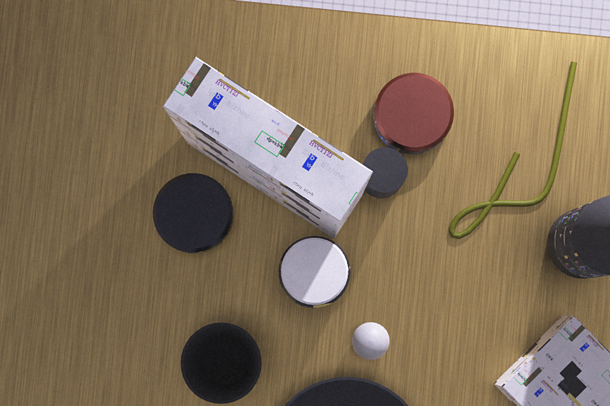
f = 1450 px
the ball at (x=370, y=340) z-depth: 1.52 m
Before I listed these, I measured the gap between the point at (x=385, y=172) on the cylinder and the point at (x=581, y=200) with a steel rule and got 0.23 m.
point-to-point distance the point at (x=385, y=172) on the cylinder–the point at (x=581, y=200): 0.23 m
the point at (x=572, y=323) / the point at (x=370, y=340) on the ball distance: 0.21 m
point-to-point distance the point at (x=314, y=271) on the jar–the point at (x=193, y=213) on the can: 0.17 m
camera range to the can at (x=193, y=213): 1.54 m
